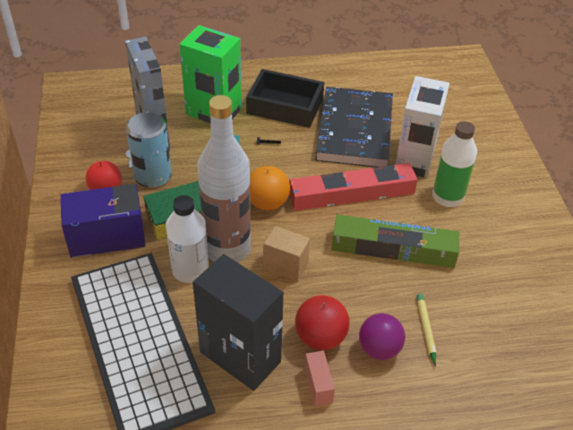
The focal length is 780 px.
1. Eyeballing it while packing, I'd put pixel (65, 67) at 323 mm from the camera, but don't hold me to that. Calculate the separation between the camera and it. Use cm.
259.7 cm
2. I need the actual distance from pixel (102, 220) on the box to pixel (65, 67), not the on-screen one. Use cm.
154.3 cm
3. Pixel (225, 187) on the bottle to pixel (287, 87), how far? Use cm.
47.7 cm
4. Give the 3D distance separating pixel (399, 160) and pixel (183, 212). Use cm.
44.4 cm
